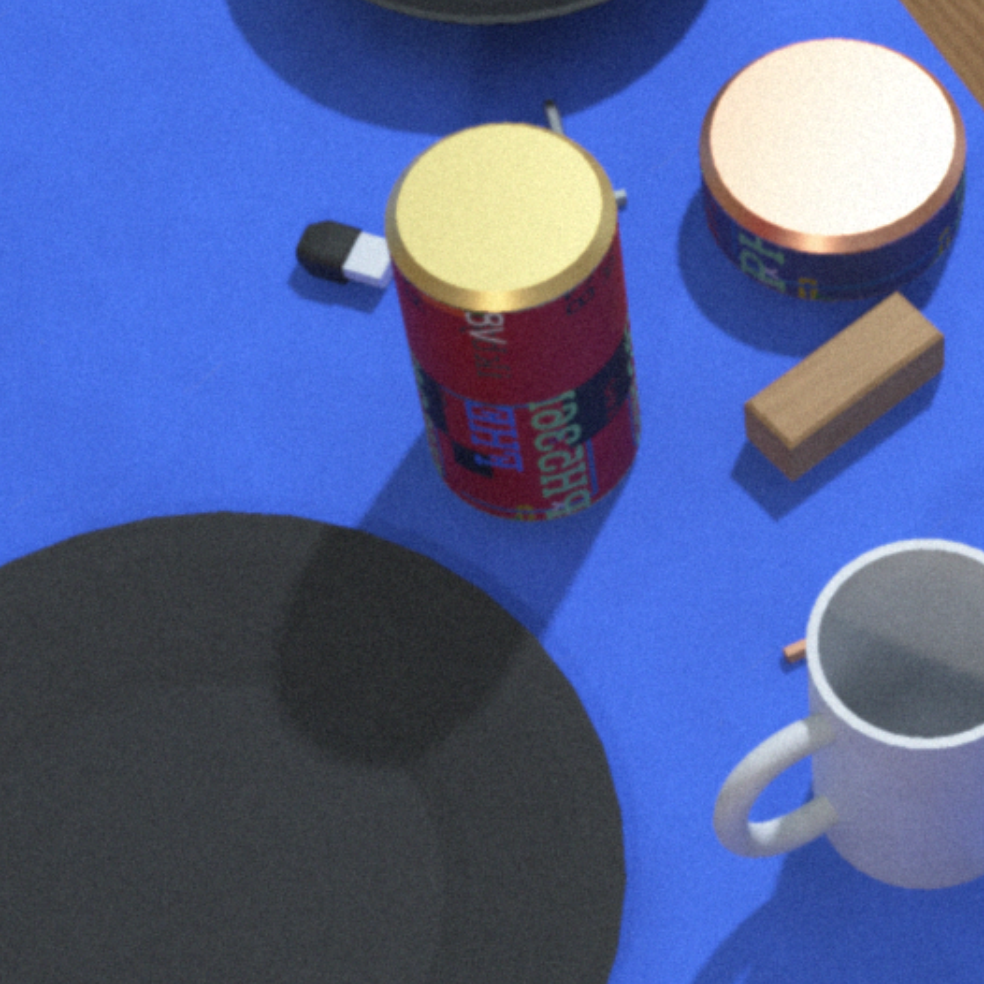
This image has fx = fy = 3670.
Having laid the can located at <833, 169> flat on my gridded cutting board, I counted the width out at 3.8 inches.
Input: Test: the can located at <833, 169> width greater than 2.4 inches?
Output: Yes
